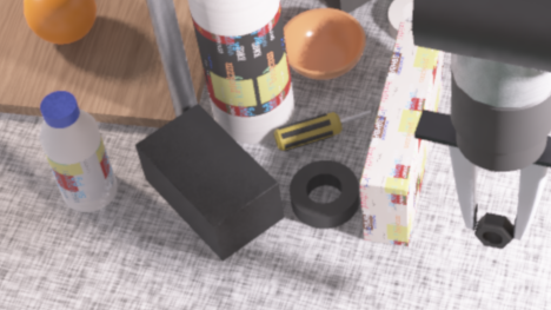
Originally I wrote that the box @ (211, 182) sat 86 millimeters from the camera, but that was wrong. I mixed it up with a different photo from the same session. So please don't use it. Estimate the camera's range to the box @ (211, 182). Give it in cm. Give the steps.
True size ~ 7.9 cm
Edges: (177, 211), (243, 149)
Apparent size = sqrt((243 - 177)**2 + (211 - 149)**2) = 91 px
Focal length ~ 1340 px
Depth = focal length * true size / apparent size = 1340 * 7.9 / 91 = 116.3 cm
